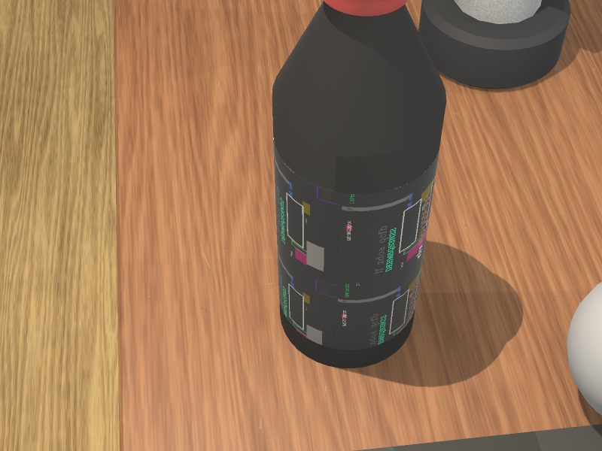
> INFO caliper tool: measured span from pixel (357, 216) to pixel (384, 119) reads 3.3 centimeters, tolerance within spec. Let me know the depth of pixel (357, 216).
The camera is 26.2 centimeters from pixel (357, 216).
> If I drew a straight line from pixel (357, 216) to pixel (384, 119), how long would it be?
You said it's 3.3 centimeters.
